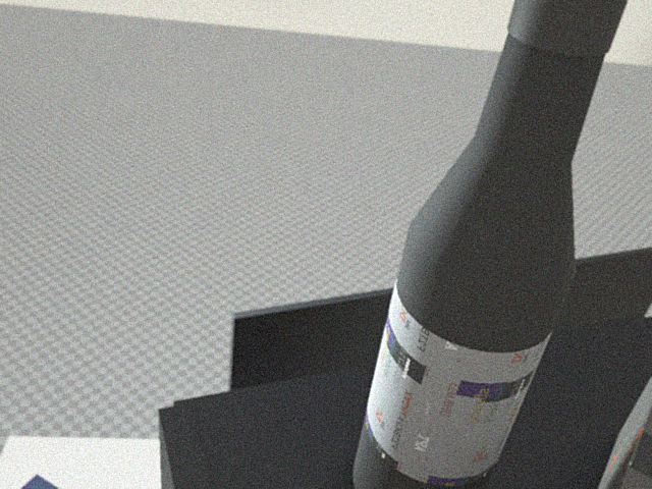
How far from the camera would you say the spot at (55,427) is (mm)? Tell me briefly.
The camera is separated from the spot at (55,427) by 1848 millimeters.
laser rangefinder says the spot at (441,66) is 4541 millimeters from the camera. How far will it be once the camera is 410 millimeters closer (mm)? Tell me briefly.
It works out to 4131 millimeters.
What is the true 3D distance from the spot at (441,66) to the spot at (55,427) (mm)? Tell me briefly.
A string stretched from the spot at (441,66) to the spot at (55,427) would measure 3521 millimeters.
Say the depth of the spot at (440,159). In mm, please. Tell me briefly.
The spot at (440,159) has a depth from the camera of 3429 millimeters.
